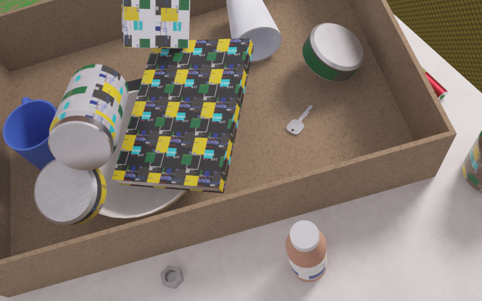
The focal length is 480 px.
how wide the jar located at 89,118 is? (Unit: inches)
3in
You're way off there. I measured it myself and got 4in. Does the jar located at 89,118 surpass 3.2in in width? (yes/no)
yes
